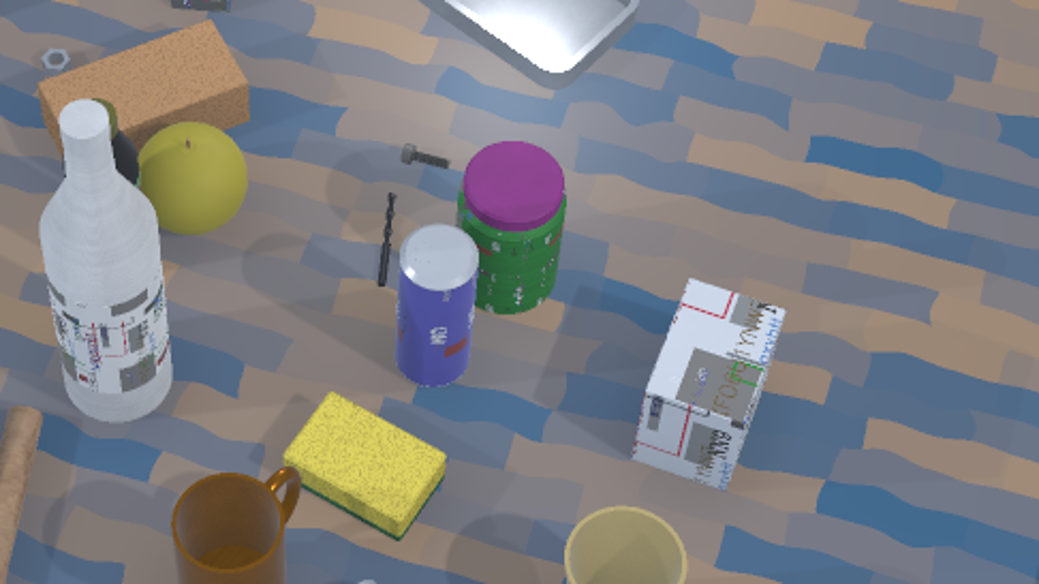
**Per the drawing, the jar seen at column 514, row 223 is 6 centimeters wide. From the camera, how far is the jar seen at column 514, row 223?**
It's 142 centimeters away.

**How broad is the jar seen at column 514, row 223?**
6 centimeters wide.

